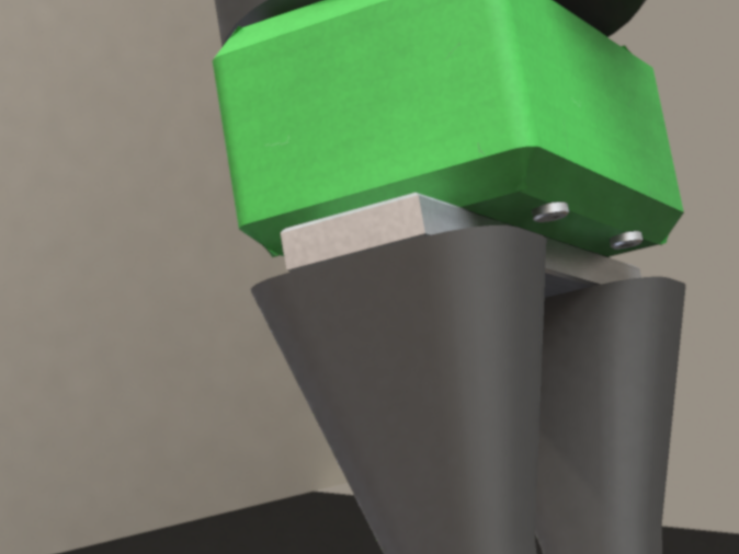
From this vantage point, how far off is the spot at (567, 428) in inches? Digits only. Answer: 11.3
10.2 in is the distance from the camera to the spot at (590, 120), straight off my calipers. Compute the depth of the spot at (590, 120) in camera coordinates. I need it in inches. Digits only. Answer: 10.2
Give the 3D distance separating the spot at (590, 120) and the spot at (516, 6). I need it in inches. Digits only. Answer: 1
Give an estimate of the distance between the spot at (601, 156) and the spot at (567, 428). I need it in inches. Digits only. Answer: 1.9
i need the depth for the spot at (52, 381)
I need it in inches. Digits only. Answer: 175.5
